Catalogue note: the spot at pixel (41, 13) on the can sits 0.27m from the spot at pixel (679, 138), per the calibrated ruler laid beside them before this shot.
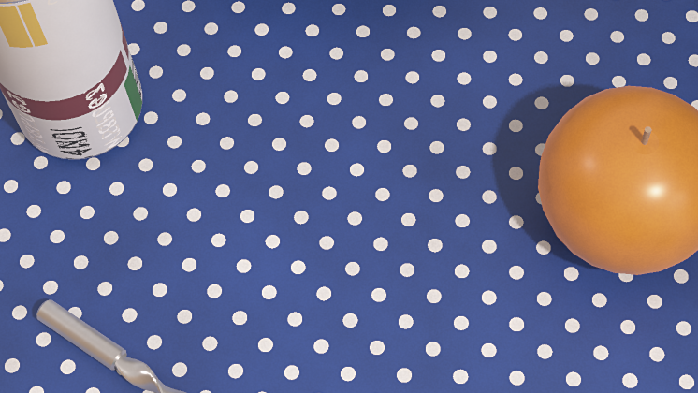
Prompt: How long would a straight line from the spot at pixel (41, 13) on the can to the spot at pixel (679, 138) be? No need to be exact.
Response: No need to estimate: it's 0.27m.

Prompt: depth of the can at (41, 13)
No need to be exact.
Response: 0.63m.

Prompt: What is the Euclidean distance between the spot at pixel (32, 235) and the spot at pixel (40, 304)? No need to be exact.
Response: 0.04m

